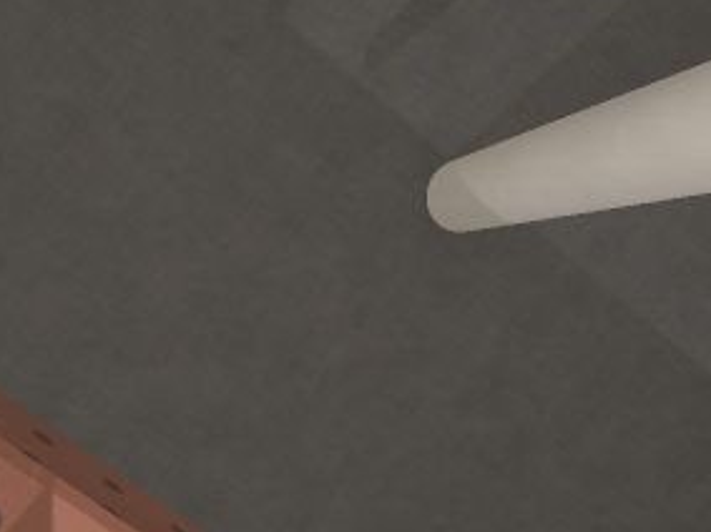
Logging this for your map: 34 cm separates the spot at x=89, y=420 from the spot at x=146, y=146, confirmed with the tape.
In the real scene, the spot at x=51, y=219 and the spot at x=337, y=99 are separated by 37.5 cm, point to point.
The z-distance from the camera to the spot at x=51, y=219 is 80.3 cm.
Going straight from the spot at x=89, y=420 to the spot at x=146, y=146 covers 34 cm.
